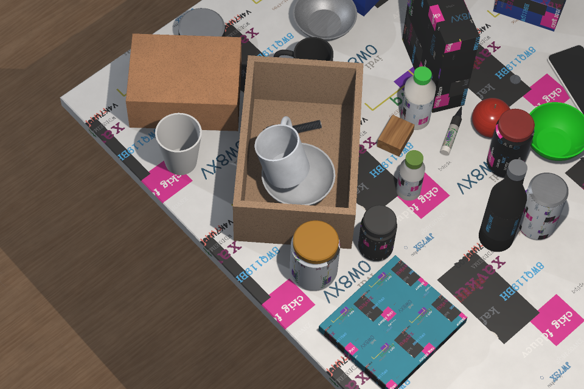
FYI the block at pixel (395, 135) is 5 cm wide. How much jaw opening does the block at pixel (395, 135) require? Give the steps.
True size: about 5.0 cm (your figure)
So the width is 5.0 cm.
